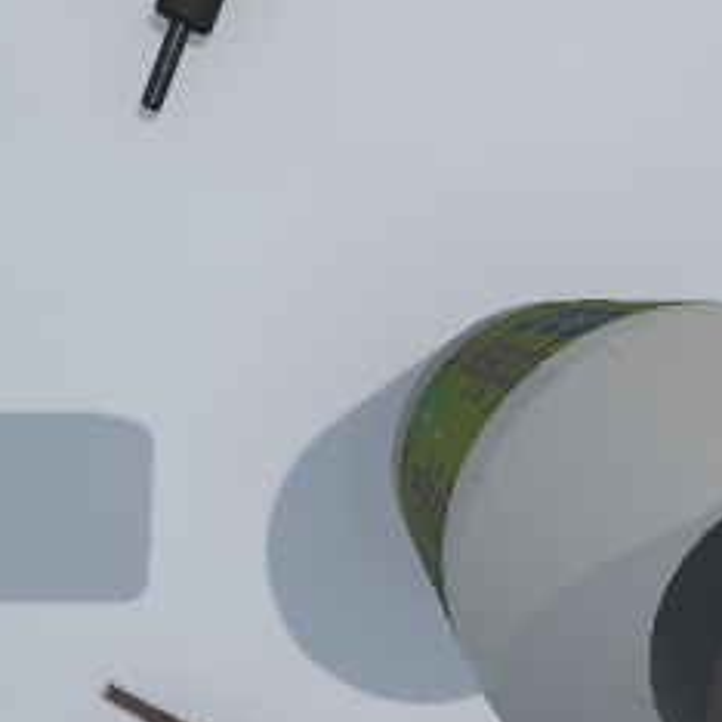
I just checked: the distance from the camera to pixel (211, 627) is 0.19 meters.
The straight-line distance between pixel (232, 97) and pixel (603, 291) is 0.07 meters.
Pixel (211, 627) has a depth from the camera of 0.19 meters.
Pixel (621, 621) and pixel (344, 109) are 0.116 meters apart.
